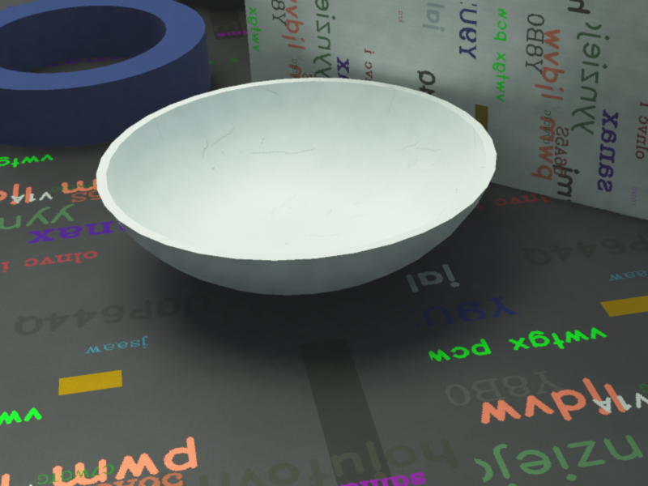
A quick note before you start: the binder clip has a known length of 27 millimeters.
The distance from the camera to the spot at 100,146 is 460 millimeters.
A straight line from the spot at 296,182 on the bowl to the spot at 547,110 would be 89 millimeters long.
